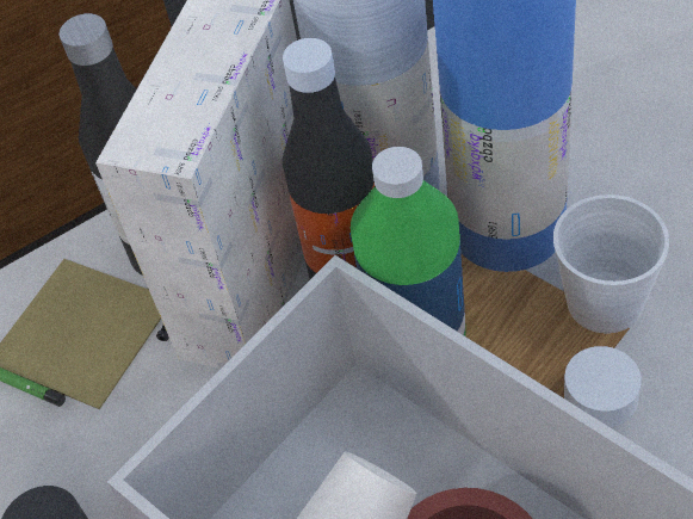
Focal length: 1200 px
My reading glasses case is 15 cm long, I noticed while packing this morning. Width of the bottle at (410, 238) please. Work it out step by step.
Distance ≈ 75.4 cm
Edge pixels: (353, 246), (460, 239)
Apparent size = √((460 - 353)² + (246 - 239)²) = 107 px
Physical size = distance × apparent size / focal length = 75.4 × 107 / 1200 = 6.7 cm
